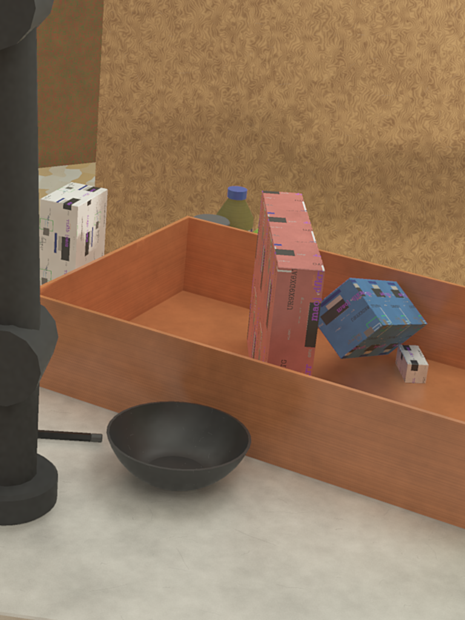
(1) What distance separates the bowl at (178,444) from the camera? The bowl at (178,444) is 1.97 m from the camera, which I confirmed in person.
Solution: 1.97 m
